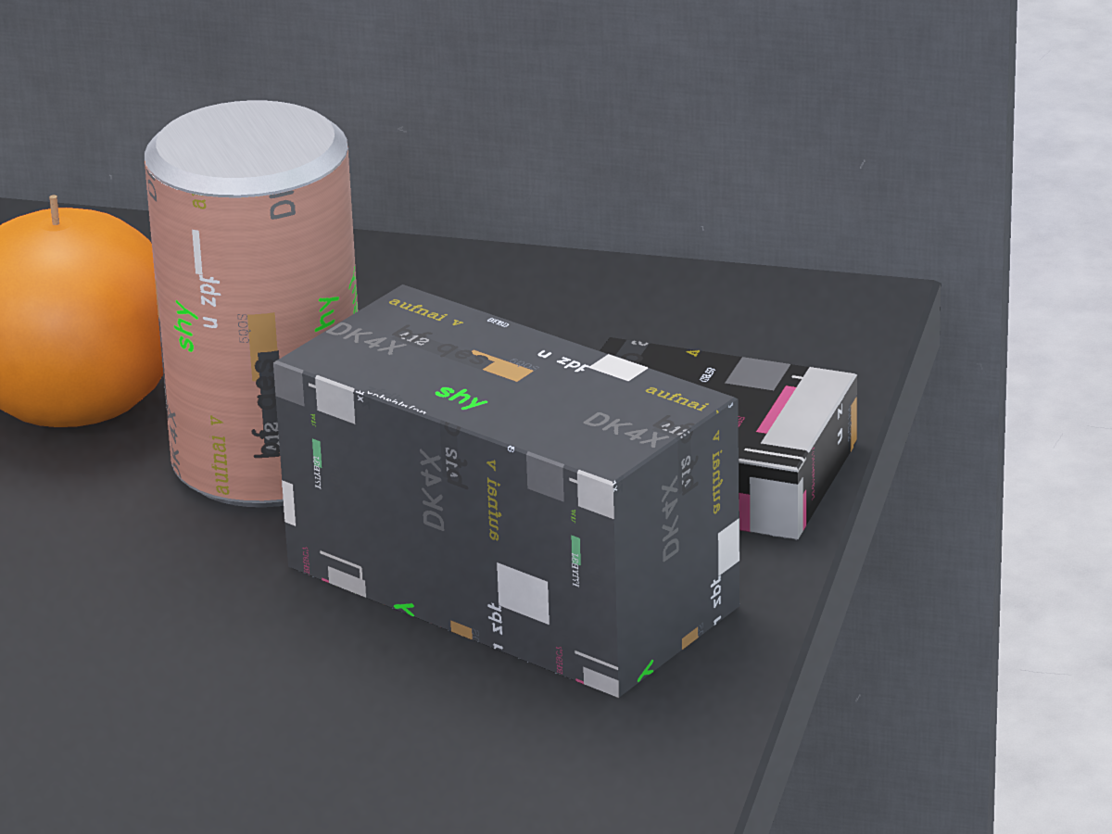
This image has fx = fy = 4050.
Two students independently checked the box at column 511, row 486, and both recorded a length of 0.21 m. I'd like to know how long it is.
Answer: 0.21 m
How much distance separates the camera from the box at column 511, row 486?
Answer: roughly 1.68 m
